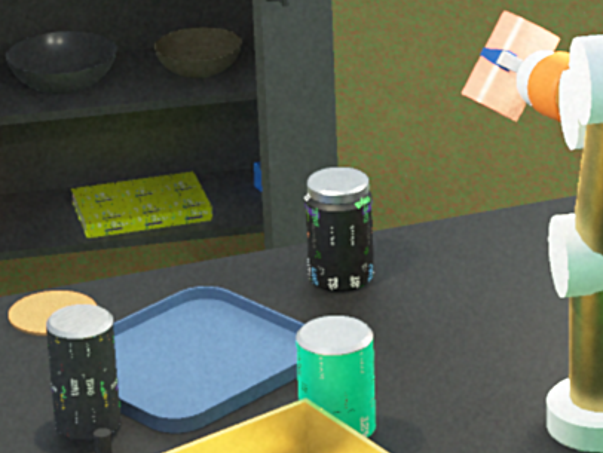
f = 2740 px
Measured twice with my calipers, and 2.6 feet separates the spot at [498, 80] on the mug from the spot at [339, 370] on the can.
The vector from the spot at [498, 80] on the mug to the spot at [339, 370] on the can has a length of 2.6 feet.
